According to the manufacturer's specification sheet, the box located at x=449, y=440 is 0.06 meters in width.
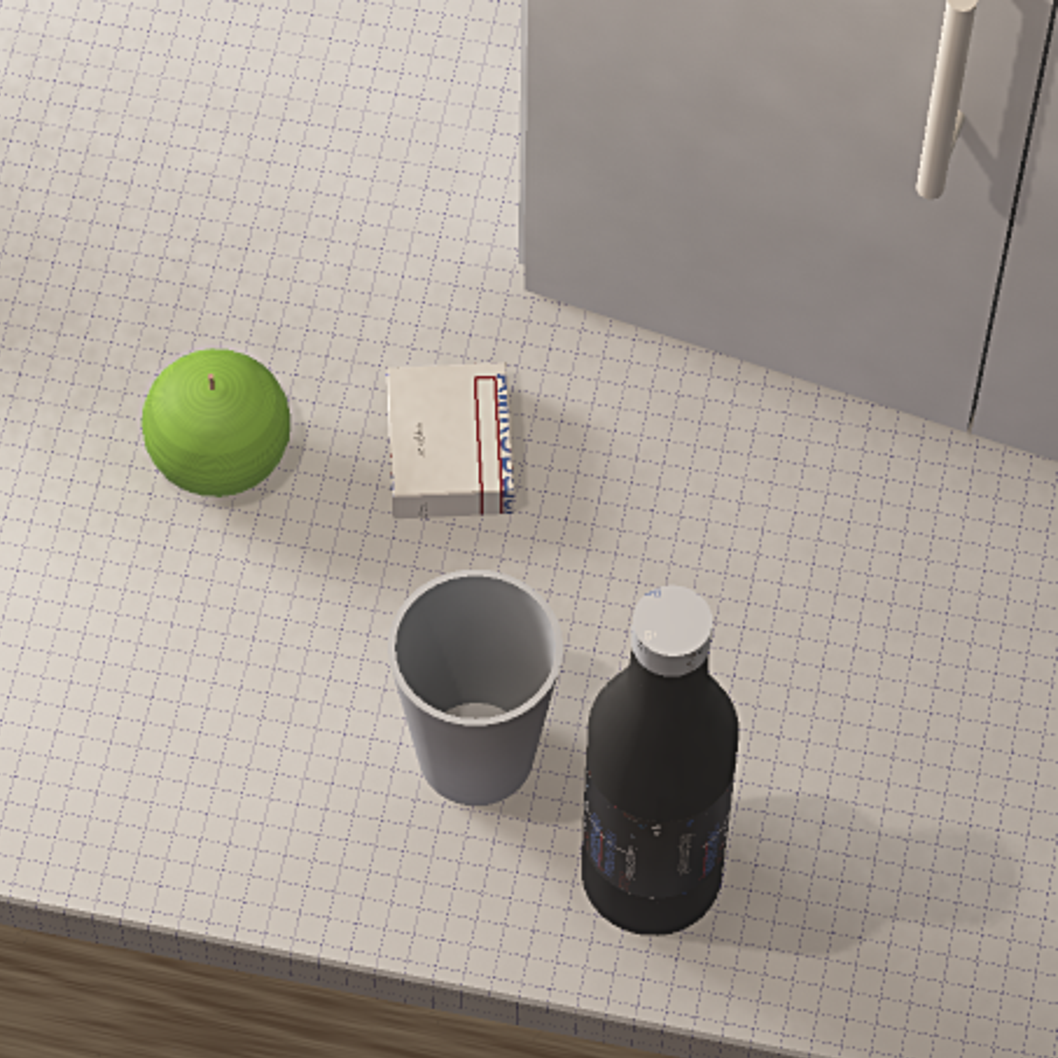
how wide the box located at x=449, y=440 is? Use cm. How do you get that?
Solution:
Real span = 6.0 cm (given)
Answer: 6.0 cm
